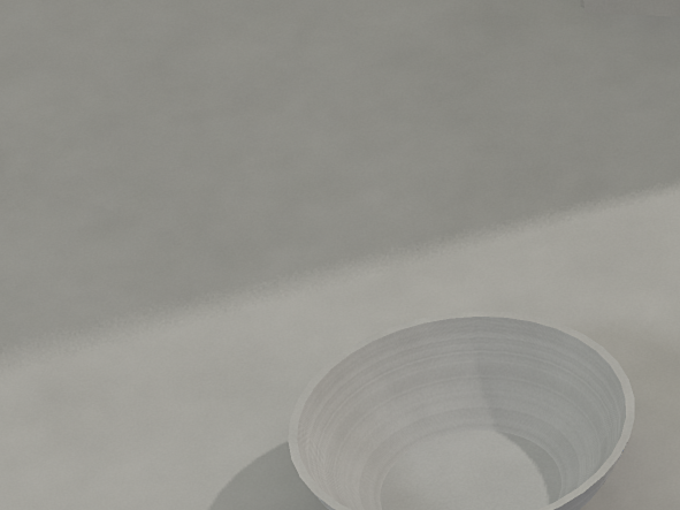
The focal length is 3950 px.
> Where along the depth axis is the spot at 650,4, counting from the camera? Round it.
1.6 m
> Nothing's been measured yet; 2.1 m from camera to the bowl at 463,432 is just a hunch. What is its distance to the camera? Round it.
1.4 m
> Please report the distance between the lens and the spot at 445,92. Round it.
1.5 m
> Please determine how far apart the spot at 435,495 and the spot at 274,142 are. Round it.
0.2 m
